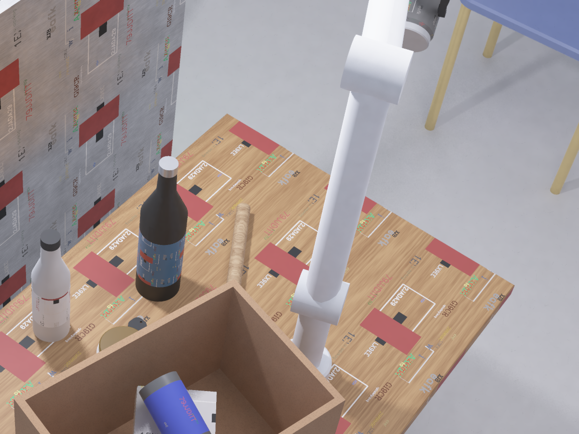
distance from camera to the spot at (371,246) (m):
2.28
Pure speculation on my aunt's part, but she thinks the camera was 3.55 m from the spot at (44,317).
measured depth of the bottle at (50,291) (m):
1.95
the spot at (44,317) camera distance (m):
2
